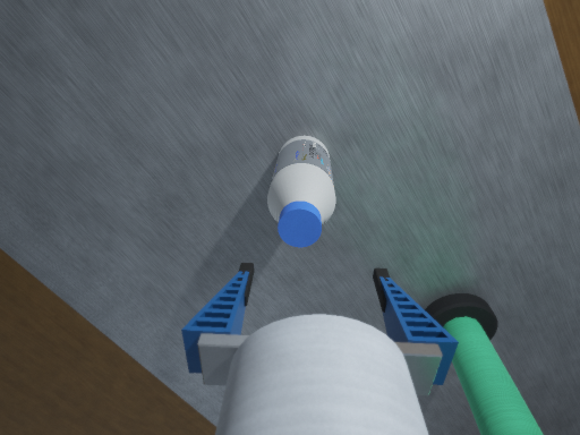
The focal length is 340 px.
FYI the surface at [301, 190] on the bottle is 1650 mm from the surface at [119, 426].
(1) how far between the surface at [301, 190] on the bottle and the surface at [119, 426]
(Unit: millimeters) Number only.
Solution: 1650
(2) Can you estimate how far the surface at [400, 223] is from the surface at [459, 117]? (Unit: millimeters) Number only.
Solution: 99
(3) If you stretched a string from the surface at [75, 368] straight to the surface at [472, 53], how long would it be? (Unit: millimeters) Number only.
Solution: 1510
